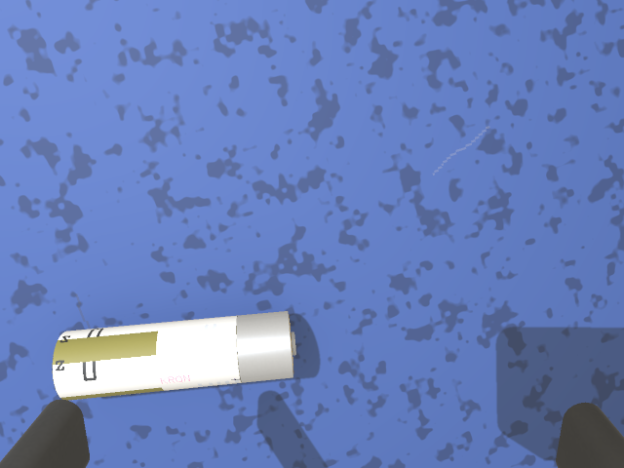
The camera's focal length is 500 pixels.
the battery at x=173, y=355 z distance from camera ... 148 millimetres.
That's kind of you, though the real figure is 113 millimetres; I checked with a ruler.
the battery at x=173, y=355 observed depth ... 113 millimetres.
